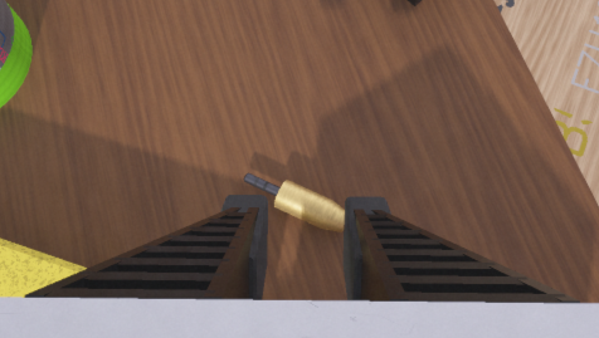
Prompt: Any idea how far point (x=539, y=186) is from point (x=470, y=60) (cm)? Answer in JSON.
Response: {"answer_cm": 5.4}

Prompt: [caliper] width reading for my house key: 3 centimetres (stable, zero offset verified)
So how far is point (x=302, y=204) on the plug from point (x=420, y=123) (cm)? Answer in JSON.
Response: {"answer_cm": 5.5}

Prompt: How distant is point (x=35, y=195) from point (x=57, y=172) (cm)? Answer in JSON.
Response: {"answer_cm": 1.1}

